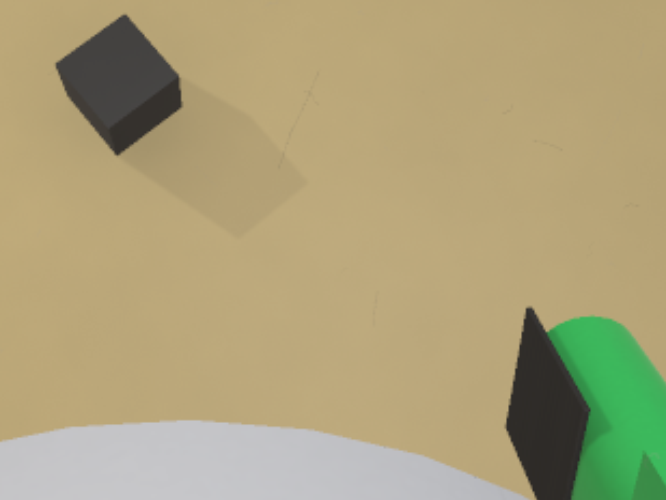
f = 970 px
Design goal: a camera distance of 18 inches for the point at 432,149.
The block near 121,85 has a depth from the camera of 13 inches.
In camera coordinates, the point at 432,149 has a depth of 15 inches.
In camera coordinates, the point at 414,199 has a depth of 15 inches.
